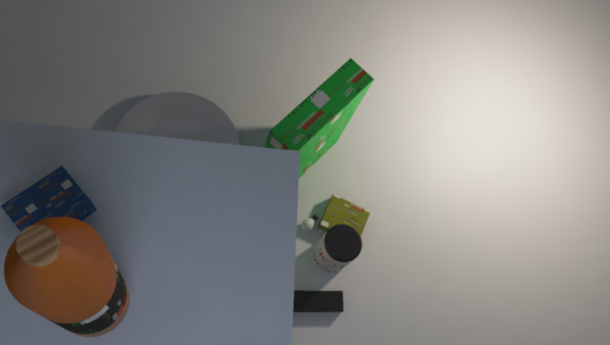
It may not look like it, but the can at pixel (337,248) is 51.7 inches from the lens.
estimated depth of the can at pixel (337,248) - 51.7 inches
